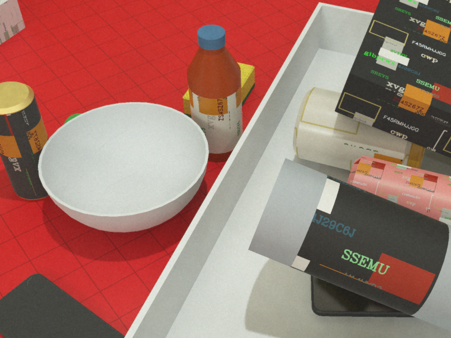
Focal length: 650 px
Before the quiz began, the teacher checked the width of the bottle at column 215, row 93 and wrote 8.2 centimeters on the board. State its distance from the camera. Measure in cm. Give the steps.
Physical size = 8.2 cm (your figure)
Edge pixels: (189, 94), (240, 92)
Apparent size = sqrt((240 - 189)**2 + (94 - 92)**2) = 51 px
Distance from the camera = focal length * physical size / apparent size = 650 * 8.2 / 51 = 104.5 cm
